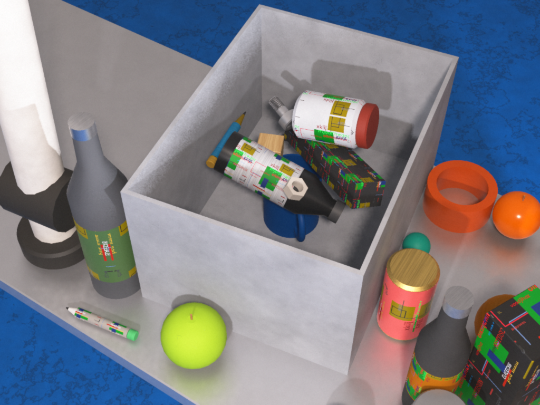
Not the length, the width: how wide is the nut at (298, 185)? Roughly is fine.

about 3 centimetres

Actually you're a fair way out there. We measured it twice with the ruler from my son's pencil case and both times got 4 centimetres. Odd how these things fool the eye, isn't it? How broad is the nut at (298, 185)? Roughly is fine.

4 centimetres

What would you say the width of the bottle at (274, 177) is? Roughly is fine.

about 8 centimetres

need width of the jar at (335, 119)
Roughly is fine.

about 9 centimetres

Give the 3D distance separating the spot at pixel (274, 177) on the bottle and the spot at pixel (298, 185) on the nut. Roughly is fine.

about 5 centimetres

